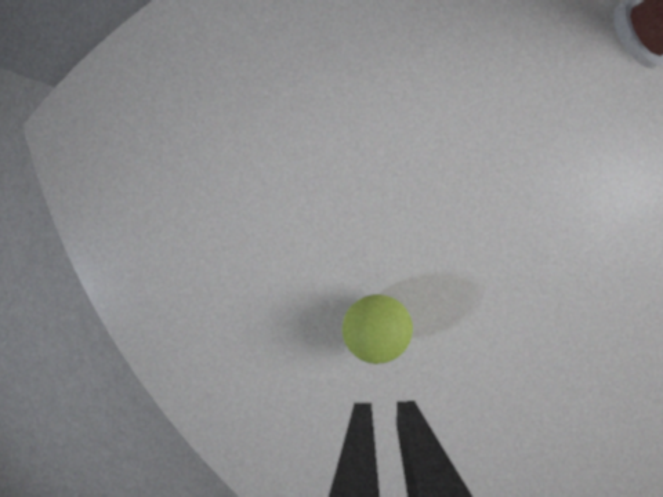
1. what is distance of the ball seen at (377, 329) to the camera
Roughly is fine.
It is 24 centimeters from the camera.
24 centimeters
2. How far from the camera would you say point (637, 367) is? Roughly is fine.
29 centimeters
